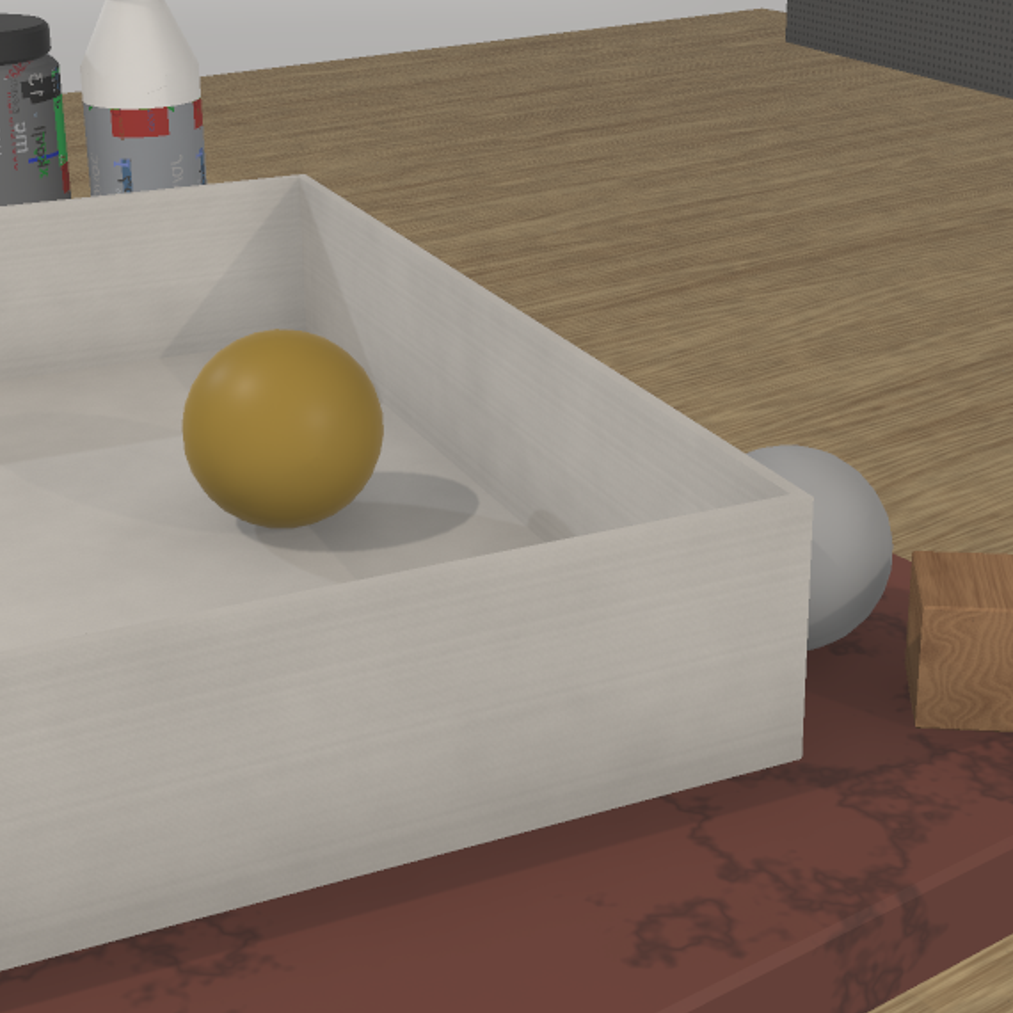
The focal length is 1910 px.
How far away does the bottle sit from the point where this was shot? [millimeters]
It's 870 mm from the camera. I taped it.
The camera is 870 mm from the bottle.

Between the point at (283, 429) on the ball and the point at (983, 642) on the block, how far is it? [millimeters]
230 mm

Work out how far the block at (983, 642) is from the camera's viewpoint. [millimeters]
The camera is 511 mm from the block at (983, 642).

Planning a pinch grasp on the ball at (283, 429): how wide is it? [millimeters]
65 mm

